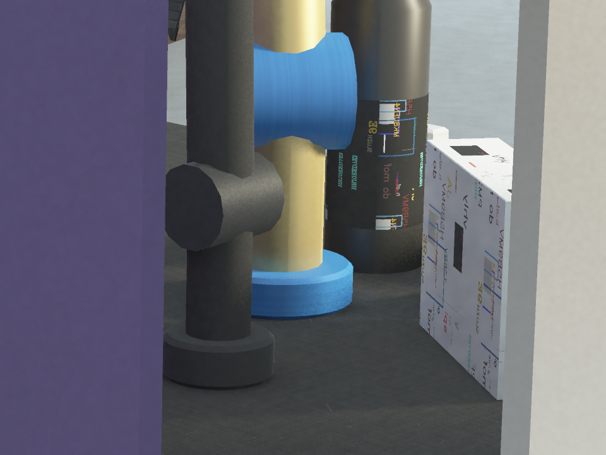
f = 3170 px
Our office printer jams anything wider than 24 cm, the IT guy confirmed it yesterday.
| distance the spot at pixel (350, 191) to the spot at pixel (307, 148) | 16 cm. |
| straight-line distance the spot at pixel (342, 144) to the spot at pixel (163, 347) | 29 cm. |
